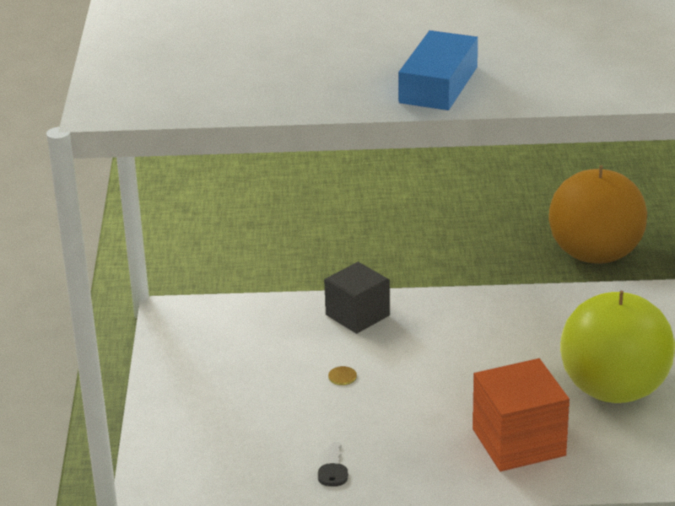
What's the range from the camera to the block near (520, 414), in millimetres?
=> 1075
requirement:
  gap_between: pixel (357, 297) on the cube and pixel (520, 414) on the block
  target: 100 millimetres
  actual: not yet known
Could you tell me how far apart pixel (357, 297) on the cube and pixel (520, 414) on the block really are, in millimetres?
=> 183
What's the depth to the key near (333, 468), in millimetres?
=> 1098
